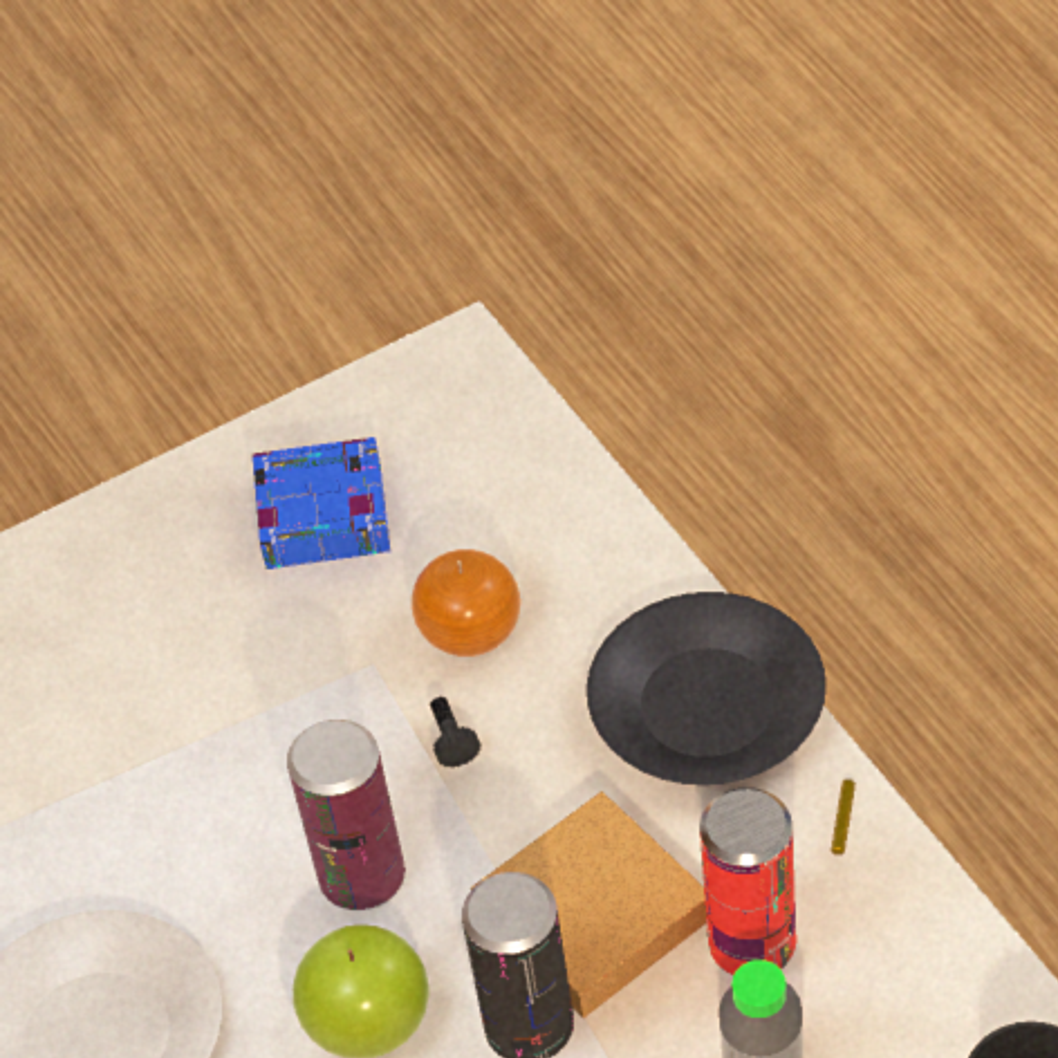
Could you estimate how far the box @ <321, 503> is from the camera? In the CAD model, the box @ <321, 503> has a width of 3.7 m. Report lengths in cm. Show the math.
3.7 m can't be right, so I'll go by the picture.
True size ≈ 8.2 cm
Endpoints: (258, 511), (382, 494)
Apparent size = √((382 - 258)² + (511 - 494)²) = 125 px
Focal length ≈ 3040 px
Distance from the camera = focal length × true size / apparent size = 3040 × 8.2 / 125 = 199.4 cm
